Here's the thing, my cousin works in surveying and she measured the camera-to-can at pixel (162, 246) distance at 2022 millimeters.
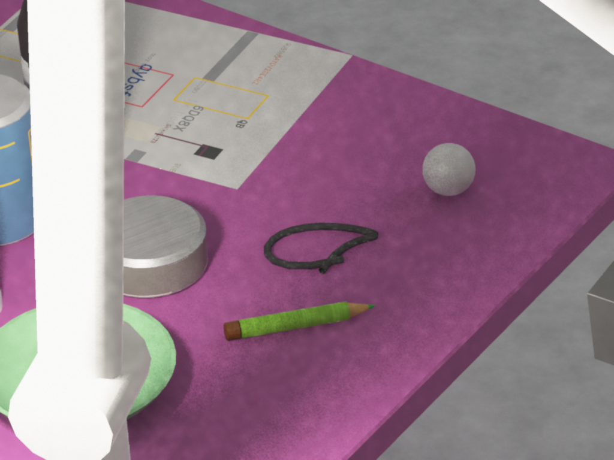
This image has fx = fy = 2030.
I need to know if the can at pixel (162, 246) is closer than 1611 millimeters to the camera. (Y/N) N
